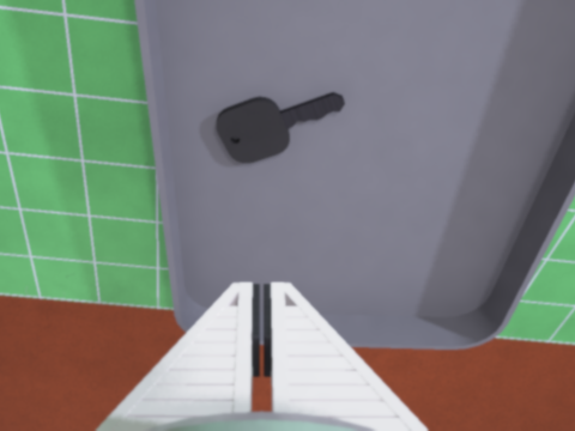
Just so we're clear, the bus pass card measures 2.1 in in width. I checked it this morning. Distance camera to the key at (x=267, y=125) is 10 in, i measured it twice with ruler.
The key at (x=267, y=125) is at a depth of 10 in.
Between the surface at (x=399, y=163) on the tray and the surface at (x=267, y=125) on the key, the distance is 2.8 in.
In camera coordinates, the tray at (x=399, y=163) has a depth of 10.9 in.
